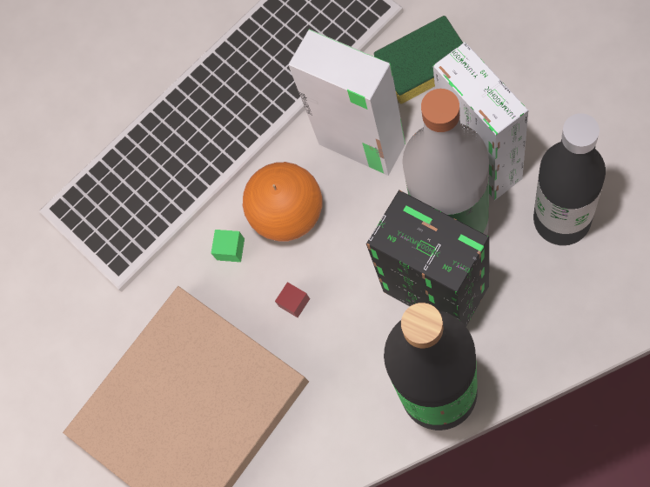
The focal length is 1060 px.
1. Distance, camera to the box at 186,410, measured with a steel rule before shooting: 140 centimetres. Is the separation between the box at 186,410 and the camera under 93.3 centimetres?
nope
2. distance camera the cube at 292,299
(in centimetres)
143
